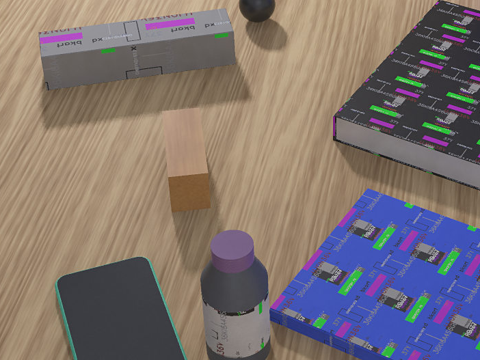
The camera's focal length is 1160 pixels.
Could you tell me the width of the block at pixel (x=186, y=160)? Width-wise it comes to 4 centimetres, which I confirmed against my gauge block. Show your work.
Physical size ≈ 4.0 cm, as given
Answer: 4.0 cm
